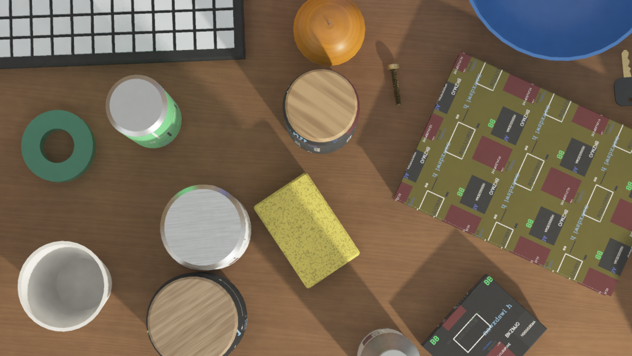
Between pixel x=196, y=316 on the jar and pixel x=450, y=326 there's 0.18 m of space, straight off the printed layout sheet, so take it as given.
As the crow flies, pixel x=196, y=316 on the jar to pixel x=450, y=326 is 0.18 m.
